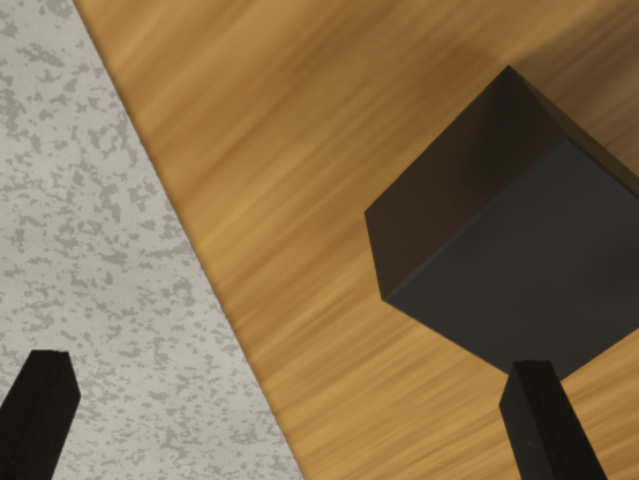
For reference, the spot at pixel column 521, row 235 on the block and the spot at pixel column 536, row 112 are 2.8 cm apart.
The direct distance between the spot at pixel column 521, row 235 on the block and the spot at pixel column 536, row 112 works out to 2.8 cm.
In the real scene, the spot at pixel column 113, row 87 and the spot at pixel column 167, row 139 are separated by 2 cm, point to point.
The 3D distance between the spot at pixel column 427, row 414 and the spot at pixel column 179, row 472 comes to 10.6 cm.
